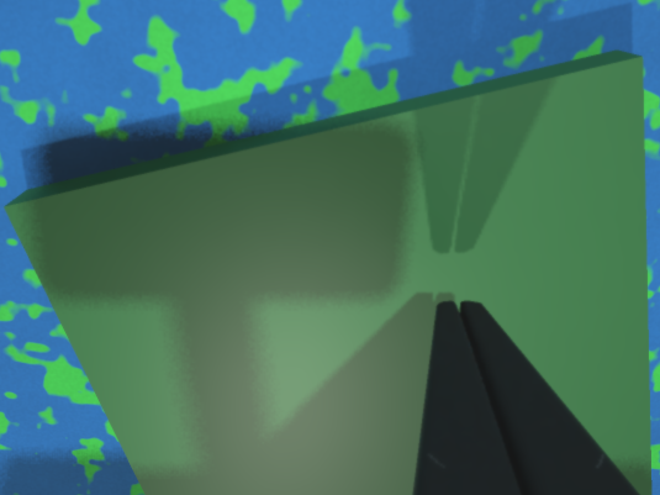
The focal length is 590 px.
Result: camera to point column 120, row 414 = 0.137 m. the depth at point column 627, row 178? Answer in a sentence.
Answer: The depth is 0.115 m.
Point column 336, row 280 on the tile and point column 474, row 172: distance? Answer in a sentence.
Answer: I get 0.036 m.
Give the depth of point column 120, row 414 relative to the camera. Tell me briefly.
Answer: From what you told me, 0.137 m.
